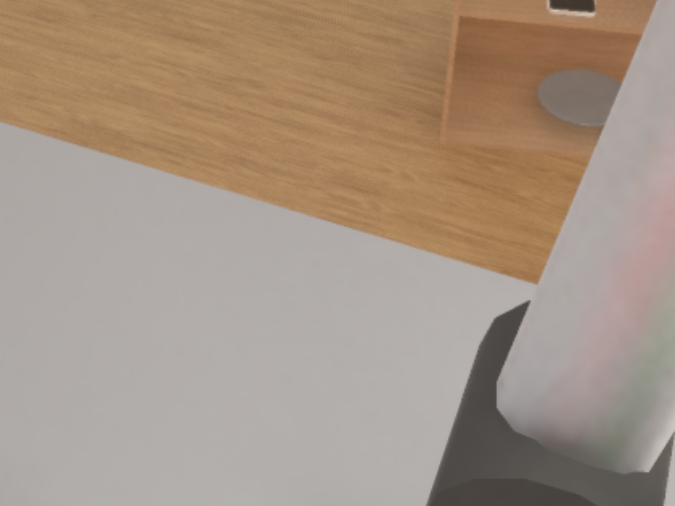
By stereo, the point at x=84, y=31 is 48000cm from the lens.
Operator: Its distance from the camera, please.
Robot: About 223.6cm, going by the photo. Is 48000cm a typo?
